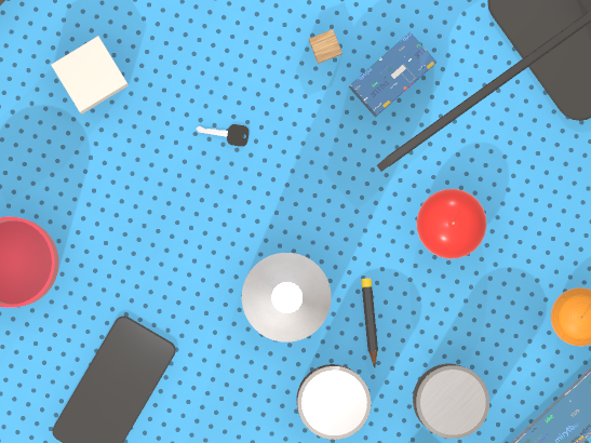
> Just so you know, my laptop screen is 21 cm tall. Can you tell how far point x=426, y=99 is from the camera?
About 490 cm
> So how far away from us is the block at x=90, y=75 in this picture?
About 484 cm
